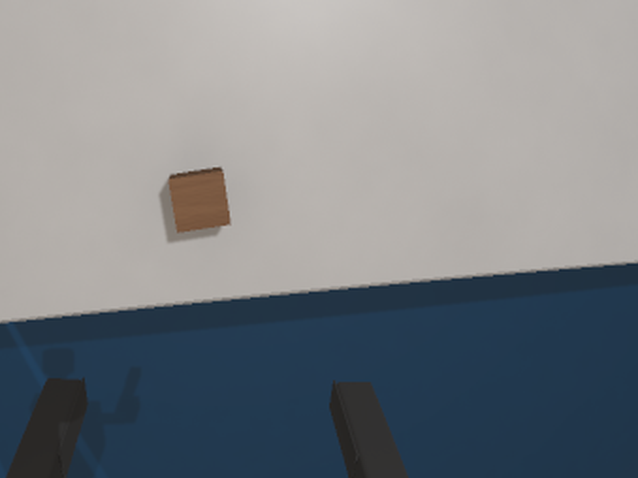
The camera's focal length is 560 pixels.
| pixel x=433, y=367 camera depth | 105.2 cm |
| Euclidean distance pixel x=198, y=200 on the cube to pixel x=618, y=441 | 137.5 cm |
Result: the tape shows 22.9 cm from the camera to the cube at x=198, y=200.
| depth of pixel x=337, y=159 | 26.2 cm |
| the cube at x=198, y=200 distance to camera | 22.9 cm |
